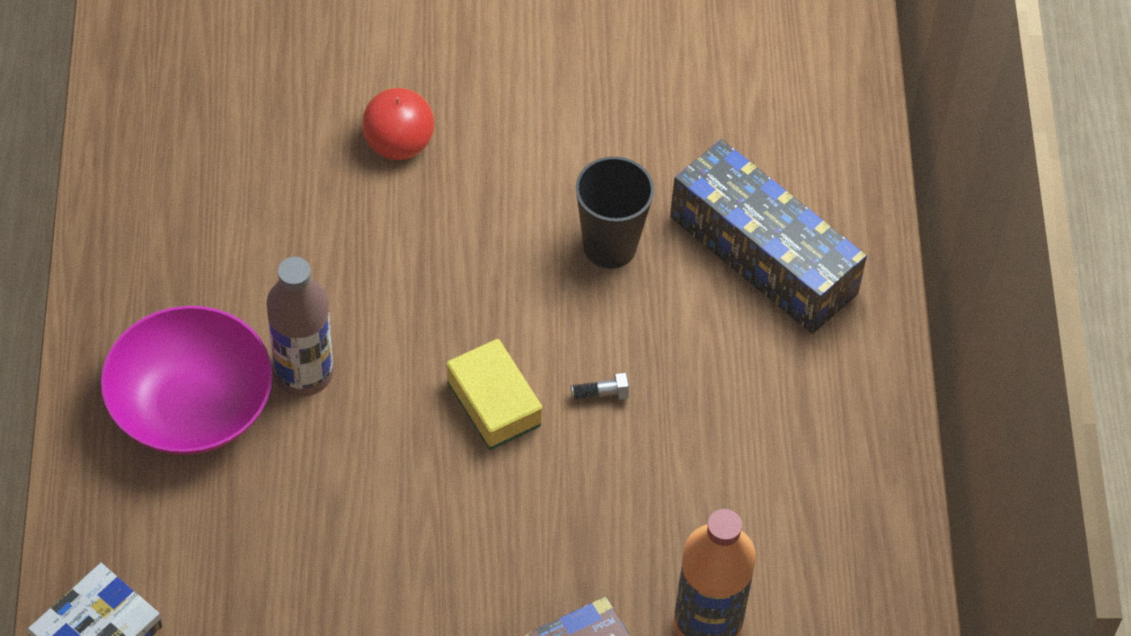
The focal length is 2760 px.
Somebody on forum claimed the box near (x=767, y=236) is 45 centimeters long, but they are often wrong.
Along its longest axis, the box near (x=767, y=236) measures 21 centimeters.
